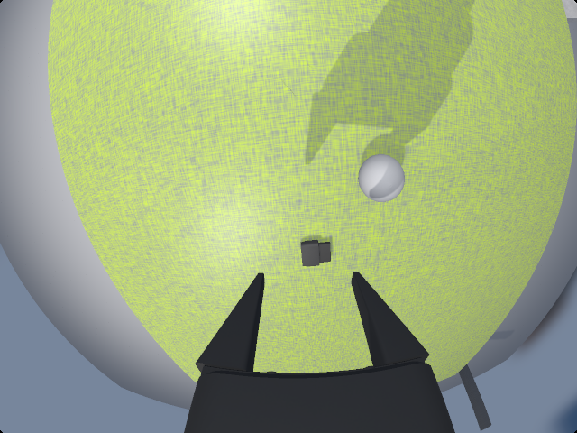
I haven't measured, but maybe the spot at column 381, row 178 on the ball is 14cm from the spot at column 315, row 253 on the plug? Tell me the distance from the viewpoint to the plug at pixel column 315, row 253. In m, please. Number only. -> 0.219
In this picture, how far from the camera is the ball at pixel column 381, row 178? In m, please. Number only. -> 0.154
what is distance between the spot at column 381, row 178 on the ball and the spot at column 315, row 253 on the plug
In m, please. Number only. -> 0.101
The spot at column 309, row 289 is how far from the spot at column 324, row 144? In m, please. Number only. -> 0.165
